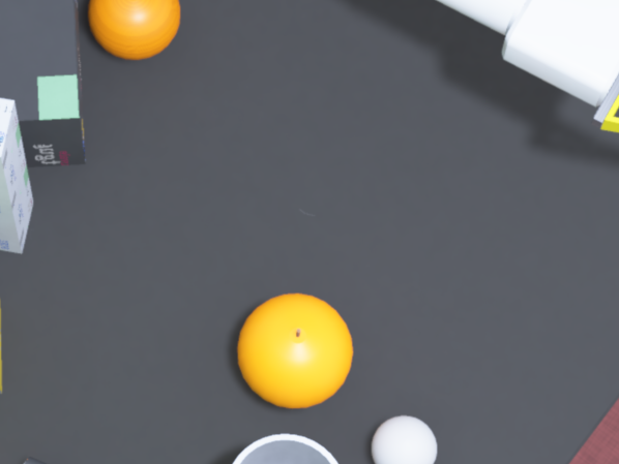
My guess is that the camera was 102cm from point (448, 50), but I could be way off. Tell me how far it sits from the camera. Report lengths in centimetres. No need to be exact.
136
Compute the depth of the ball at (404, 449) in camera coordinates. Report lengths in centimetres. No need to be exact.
123
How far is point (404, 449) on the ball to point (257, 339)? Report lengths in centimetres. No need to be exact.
11
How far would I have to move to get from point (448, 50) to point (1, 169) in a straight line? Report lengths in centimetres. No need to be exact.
35
